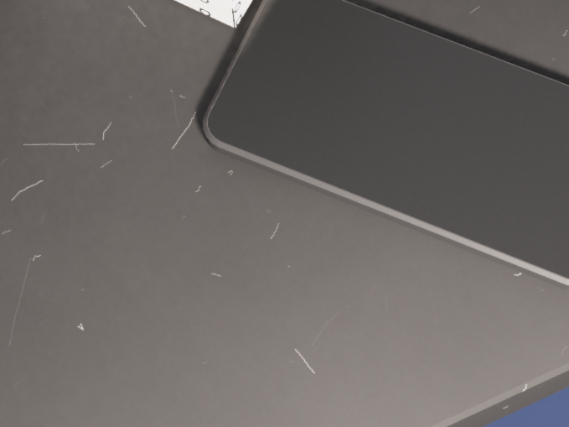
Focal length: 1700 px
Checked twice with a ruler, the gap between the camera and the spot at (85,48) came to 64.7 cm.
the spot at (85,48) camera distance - 64.7 cm
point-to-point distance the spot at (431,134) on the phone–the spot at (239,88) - 7.3 cm
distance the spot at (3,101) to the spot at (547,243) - 20.8 cm
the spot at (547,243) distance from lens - 60.3 cm
